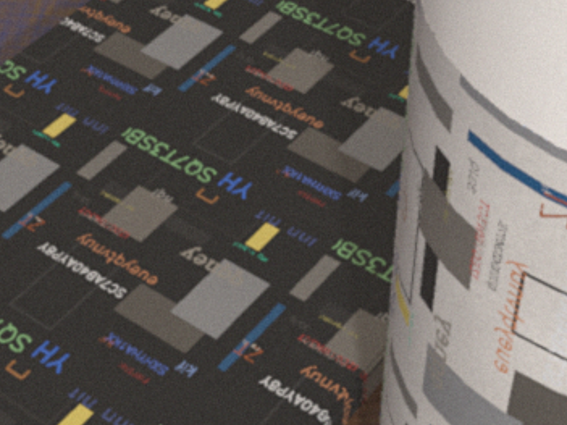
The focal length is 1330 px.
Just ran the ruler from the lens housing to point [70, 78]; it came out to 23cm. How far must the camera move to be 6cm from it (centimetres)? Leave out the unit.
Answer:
17
